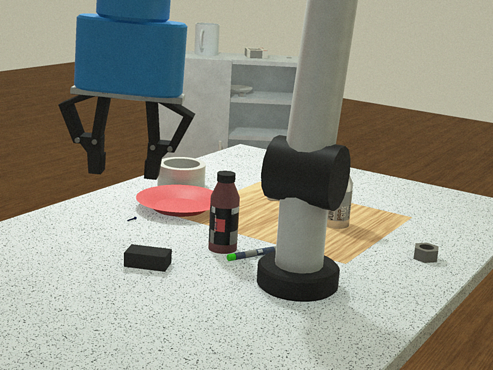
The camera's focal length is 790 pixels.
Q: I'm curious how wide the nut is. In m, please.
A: Width-wise, the nut comes in at 0.04 m.
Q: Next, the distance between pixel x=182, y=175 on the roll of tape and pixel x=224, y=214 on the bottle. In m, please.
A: The distance from pixel x=182, y=175 on the roll of tape to pixel x=224, y=214 on the bottle is 0.33 m.
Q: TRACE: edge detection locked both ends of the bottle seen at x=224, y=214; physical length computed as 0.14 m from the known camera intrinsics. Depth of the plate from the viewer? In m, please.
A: The camera is separated from the plate by 1.57 m.
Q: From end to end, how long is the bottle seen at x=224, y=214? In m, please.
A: The longest visible dimension of the bottle seen at x=224, y=214 is 0.14 m.
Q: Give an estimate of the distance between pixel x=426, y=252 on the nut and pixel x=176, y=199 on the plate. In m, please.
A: As the crow flies, pixel x=426, y=252 on the nut to pixel x=176, y=199 on the plate is 0.51 m.
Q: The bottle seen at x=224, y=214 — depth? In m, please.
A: Seen from the camera, the bottle seen at x=224, y=214 lies at a depth of 1.3 m.
